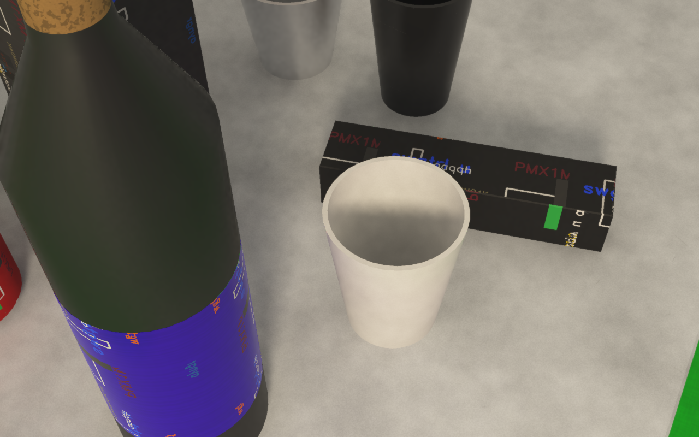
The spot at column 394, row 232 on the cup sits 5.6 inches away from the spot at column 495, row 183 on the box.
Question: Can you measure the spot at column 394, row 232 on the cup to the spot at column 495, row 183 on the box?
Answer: 5.6 inches

